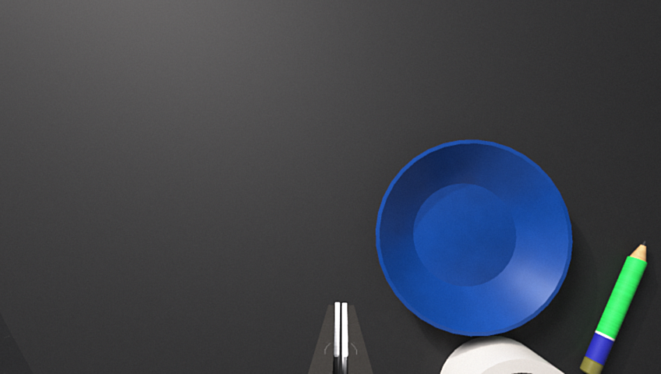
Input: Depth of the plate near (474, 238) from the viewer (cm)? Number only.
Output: 30.1
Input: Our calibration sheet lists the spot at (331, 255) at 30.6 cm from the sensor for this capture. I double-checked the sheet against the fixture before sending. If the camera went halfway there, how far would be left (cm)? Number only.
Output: 15.3
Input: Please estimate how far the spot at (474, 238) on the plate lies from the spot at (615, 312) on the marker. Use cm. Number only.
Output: 12.3
